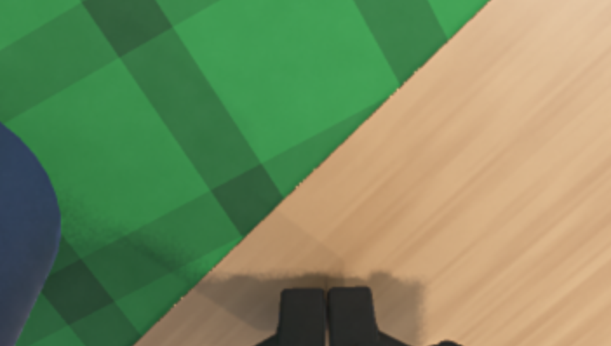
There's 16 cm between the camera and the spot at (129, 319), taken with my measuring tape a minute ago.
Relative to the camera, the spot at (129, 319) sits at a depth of 16 cm.
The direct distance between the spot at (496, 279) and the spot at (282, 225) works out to 5 cm.
